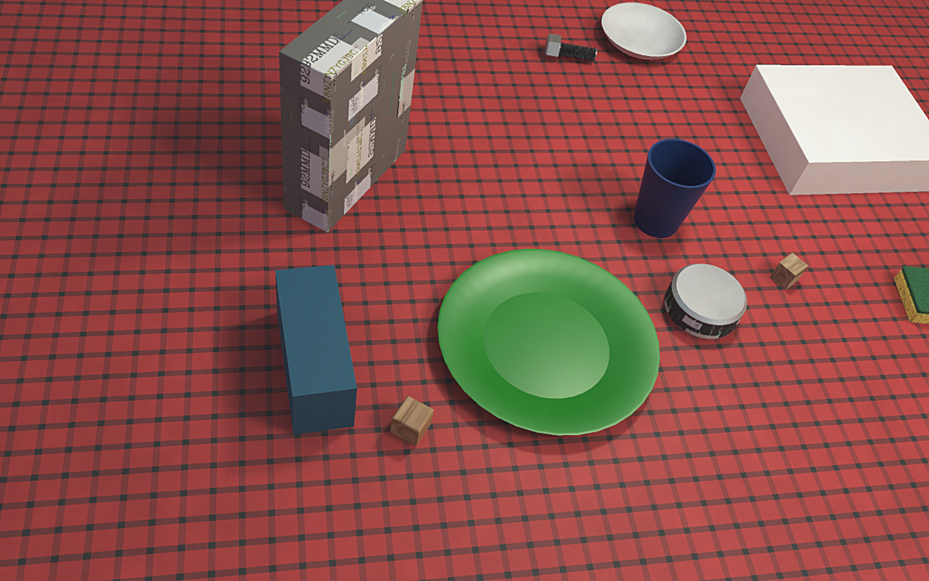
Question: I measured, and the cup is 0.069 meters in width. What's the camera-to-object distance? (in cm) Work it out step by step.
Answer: Real span ≈ 6.9 cm, as given
Edges: (645, 170), (694, 205)
Span in pixels = sqrt((694 - 645)^2 + (205 - 170)^2) = 60 px
Focal length ≈ 910 px
Distance = focal length * real span / span in pixels = 910 * 6.9 / 60 = 104.7 cm
